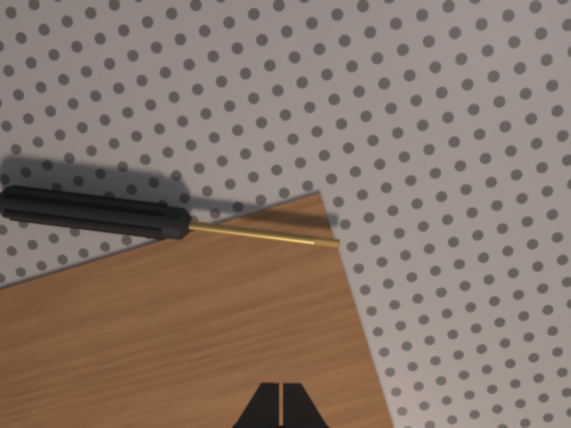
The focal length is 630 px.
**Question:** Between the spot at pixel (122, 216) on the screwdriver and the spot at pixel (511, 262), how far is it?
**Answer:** 15.5 centimeters

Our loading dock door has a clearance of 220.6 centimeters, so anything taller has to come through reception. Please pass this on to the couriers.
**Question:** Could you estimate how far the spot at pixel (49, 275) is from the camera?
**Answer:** 26.2 centimeters

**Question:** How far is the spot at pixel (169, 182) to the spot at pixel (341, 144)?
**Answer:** 7 centimeters

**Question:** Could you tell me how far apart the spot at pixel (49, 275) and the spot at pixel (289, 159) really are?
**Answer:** 11.3 centimeters

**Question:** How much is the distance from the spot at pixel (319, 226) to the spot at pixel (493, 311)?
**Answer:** 8 centimeters

